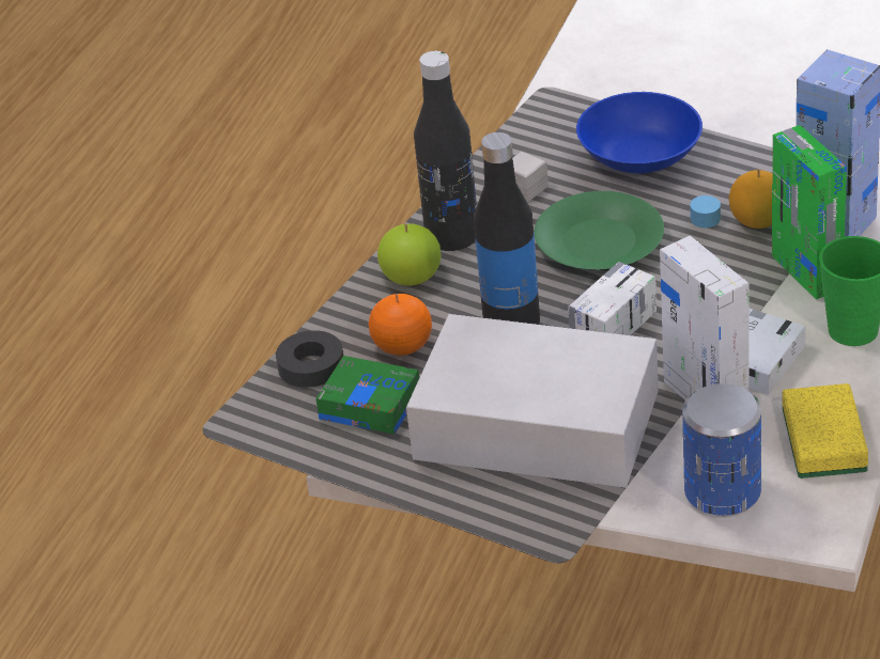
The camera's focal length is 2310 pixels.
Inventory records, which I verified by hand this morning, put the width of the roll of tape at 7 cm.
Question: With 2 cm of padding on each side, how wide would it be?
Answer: That would be 11 cm.

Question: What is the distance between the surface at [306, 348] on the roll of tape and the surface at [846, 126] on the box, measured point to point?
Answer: Straight line: 64 cm.

